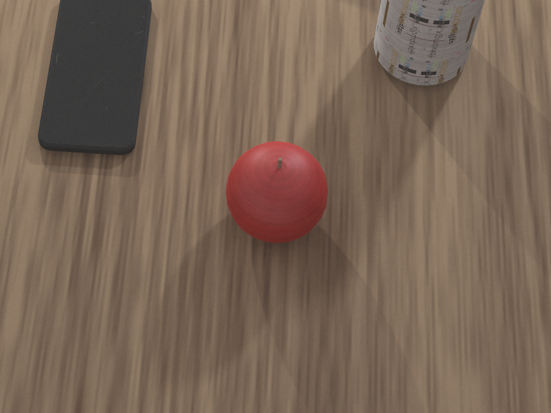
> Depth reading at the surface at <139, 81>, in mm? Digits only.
978
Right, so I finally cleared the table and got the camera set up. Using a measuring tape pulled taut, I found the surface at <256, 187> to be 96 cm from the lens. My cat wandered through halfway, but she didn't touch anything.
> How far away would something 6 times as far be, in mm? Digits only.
5760
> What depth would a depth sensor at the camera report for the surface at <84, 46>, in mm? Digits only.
1089
